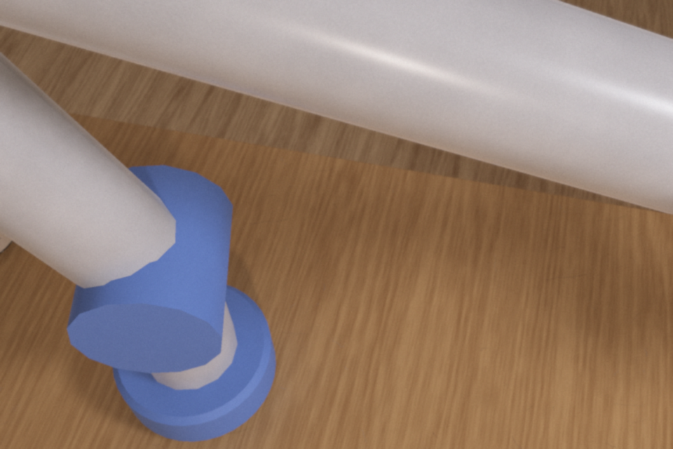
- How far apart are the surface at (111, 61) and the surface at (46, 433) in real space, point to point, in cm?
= 162
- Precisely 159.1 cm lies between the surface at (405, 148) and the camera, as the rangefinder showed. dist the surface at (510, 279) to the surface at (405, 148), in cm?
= 111.5
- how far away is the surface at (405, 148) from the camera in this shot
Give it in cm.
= 159.1
